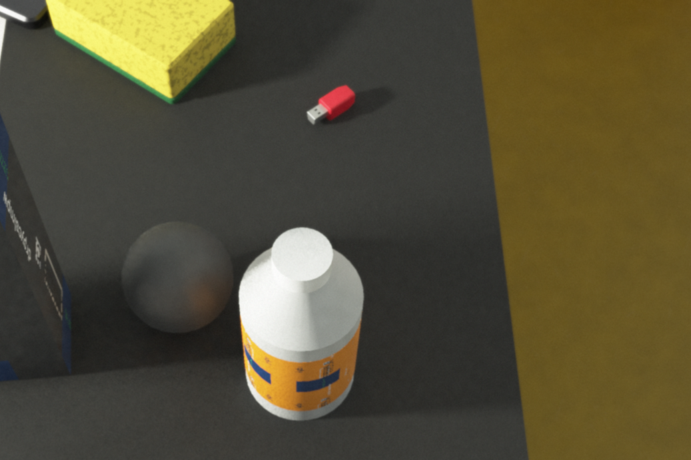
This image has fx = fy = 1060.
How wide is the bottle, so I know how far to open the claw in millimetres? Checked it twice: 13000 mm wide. About 62 mm, going by the photo. Is 13000 mm a typo?
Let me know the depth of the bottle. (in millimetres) 533 mm.
